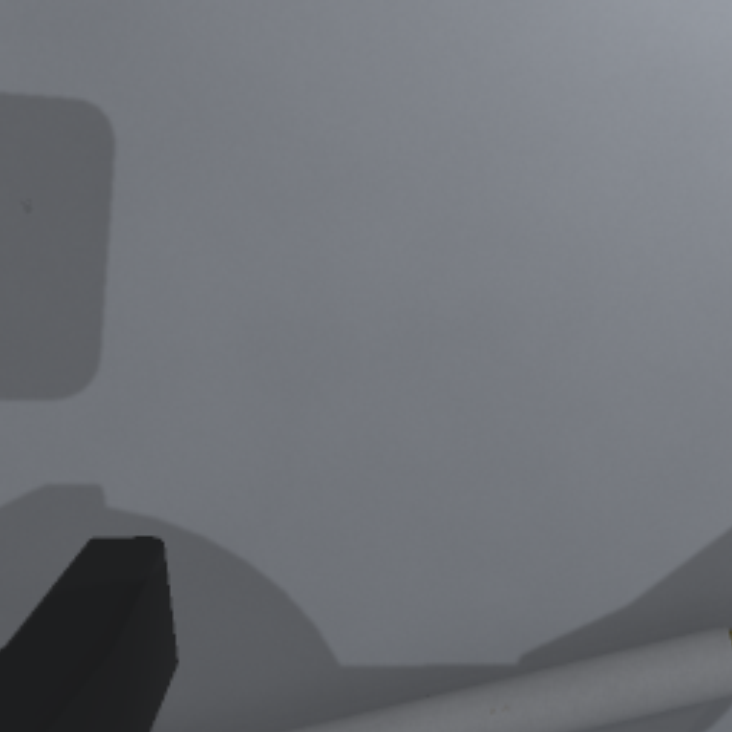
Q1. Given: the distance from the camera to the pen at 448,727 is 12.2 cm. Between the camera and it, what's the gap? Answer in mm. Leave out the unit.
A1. 122

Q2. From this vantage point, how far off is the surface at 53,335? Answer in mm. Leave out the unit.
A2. 118

